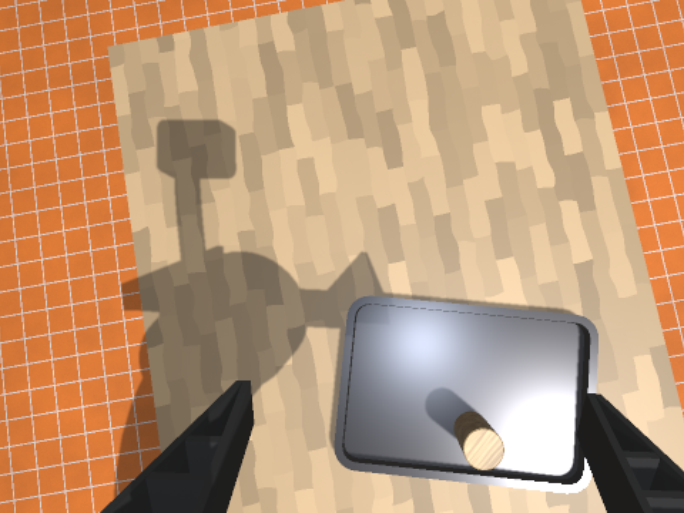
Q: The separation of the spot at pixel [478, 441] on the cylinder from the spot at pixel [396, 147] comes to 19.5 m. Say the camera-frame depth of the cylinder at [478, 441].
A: 29.1 centimeters.
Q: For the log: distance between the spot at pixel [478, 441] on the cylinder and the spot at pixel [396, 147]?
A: It looks closer to 19.5 centimeters, so I'd double-check that 19.5 m.
